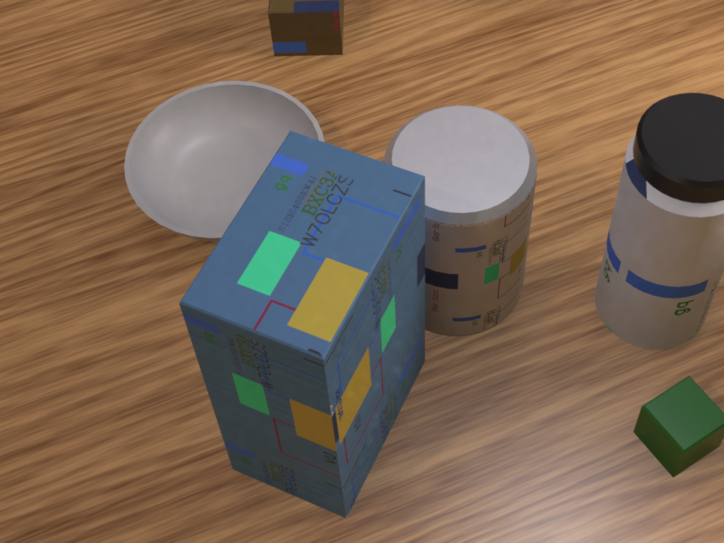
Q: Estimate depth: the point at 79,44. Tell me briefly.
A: 0.776 metres.
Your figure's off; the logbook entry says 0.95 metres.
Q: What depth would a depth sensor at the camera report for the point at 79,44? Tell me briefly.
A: 0.95 metres from the camera.
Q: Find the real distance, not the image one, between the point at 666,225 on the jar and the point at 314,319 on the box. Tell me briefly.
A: Straight line: 0.219 metres.
